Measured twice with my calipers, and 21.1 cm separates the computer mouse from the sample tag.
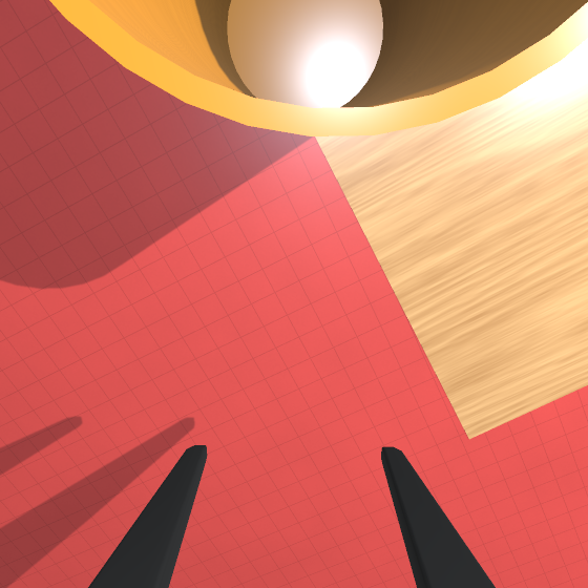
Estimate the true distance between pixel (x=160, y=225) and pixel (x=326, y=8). 9.5 cm.
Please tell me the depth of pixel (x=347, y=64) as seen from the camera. 13.8 cm.
